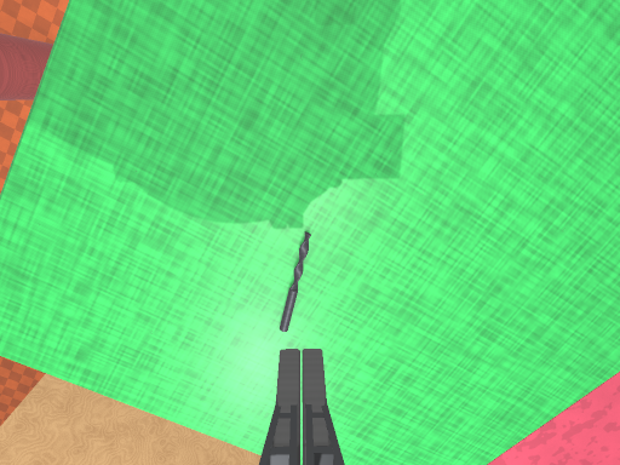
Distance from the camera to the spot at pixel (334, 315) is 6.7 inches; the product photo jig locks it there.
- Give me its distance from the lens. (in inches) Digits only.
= 6.7
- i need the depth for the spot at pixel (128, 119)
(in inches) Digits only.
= 5.4
